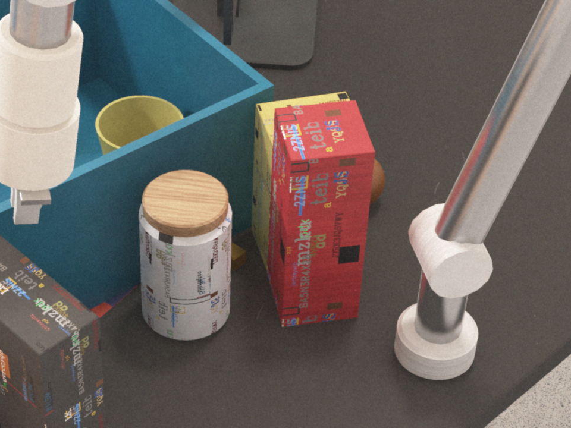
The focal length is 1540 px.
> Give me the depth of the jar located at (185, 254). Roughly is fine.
53 inches.
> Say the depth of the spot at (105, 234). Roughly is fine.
55 inches.
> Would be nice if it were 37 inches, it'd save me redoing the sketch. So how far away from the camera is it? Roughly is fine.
55 inches.
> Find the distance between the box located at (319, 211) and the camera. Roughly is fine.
53 inches.
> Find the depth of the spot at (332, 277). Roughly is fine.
56 inches.
